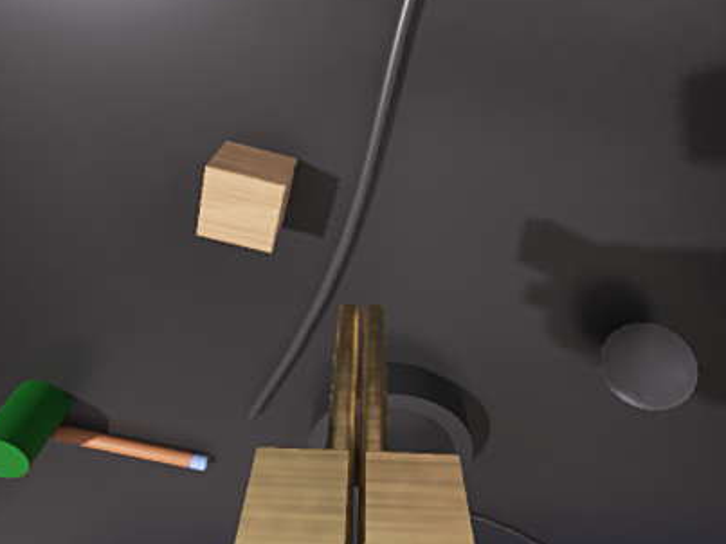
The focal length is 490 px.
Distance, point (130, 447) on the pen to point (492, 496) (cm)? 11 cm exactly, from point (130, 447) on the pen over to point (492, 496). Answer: 11
